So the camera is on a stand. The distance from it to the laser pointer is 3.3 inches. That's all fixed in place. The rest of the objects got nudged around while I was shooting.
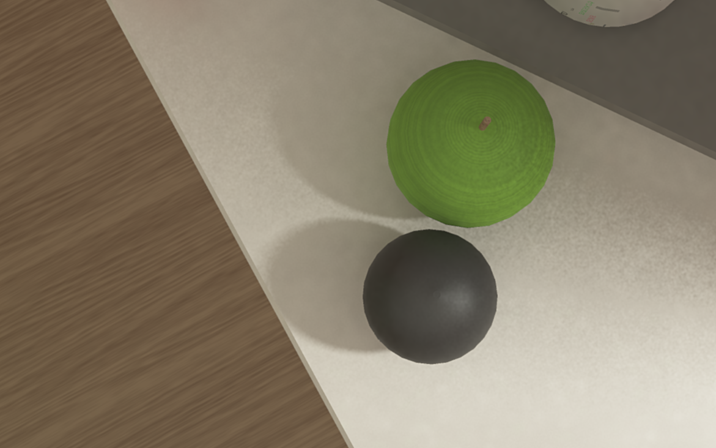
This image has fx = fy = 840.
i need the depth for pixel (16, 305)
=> 42.7 inches
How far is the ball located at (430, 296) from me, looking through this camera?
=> 11.3 inches
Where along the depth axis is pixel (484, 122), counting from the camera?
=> 10.9 inches
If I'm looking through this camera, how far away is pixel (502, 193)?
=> 11.5 inches
